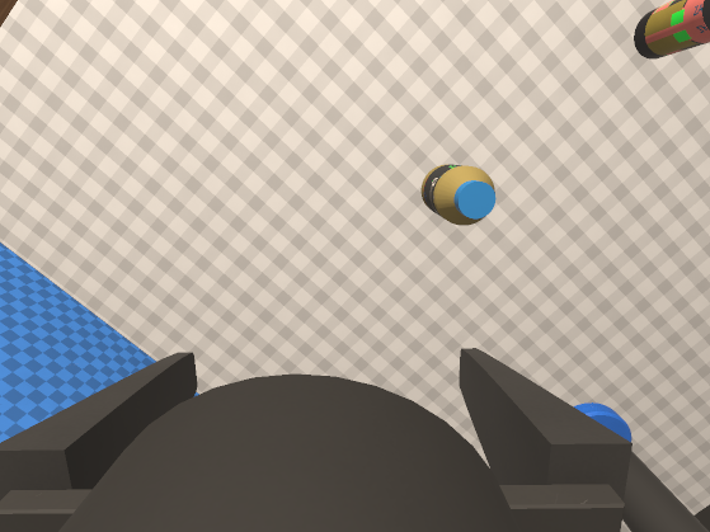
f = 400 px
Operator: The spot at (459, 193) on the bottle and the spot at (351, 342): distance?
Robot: ~22.6 cm
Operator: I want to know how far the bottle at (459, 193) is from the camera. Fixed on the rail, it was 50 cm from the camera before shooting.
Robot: 50 cm
